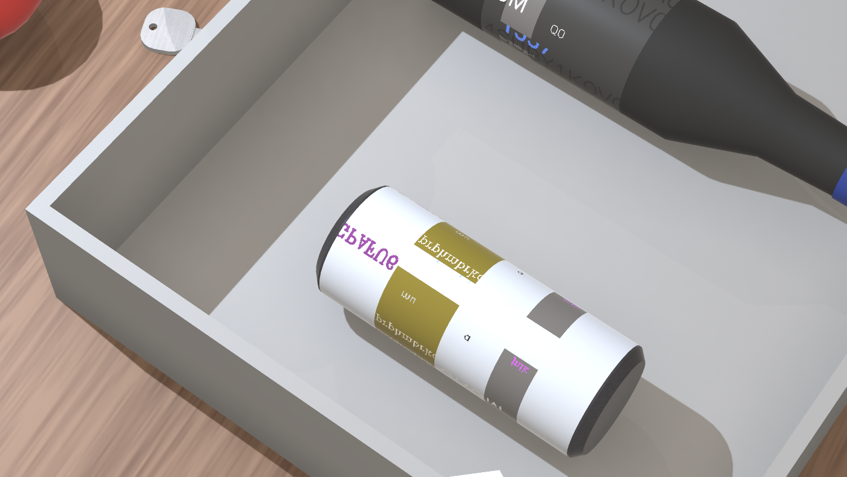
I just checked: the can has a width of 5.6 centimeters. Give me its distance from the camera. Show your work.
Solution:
Physical span = 5.6 cm (as stated)
Endpoints: (442, 372), (512, 264)
Span in pixels = sqrt((512 - 442)^2 + (372 - 264)^2) = 129 px
Focal length: about 1780 px
Distance = focal length * physical span / span in pixels = 1780 * 5.6 / 129 = 77.3 cm
